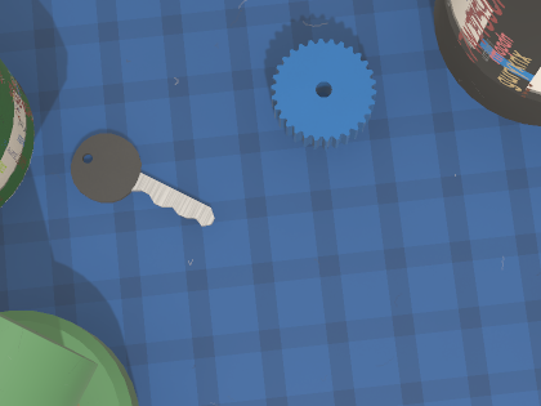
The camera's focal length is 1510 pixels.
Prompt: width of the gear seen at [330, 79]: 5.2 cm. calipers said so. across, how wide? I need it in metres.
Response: 0.052

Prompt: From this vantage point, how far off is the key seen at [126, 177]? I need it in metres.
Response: 0.773

